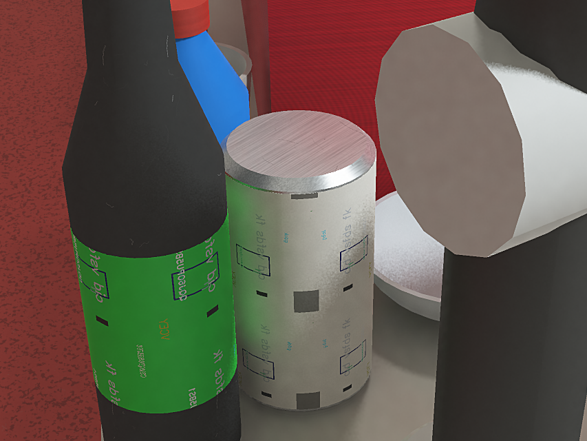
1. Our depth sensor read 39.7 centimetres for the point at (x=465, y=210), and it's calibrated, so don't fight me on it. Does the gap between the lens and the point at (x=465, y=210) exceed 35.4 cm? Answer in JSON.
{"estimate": true}
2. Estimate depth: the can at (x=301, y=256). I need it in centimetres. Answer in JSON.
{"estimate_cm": 57.1}
